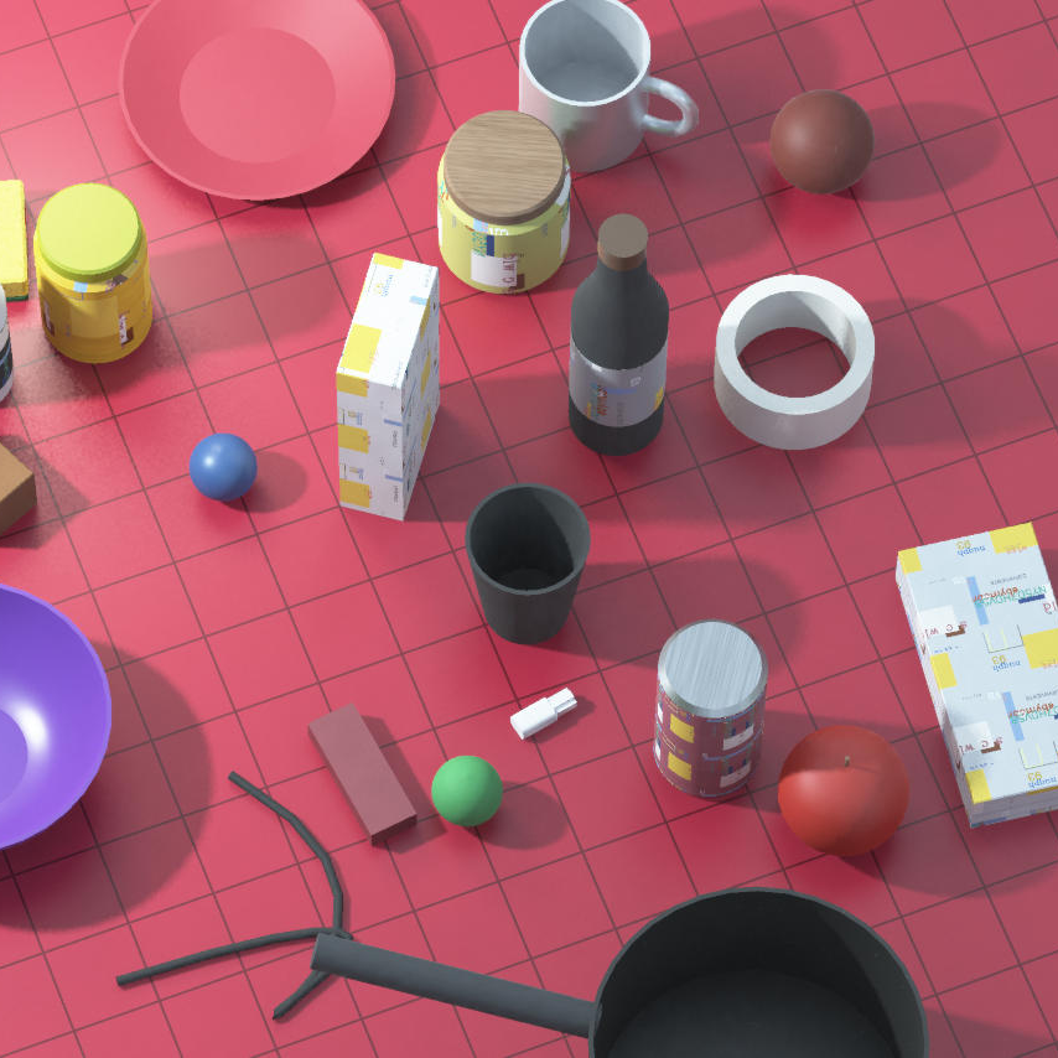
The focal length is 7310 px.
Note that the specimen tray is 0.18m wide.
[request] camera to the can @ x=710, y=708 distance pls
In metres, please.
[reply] 4.37m
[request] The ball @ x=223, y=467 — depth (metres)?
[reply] 4.54m
